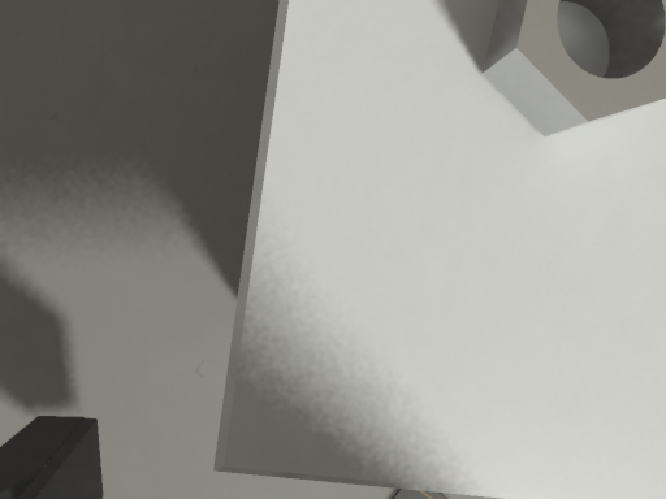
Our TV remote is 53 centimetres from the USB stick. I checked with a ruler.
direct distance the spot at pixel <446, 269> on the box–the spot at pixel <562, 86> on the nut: 1.6 centimetres
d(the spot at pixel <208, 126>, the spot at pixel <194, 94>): 0.7 centimetres
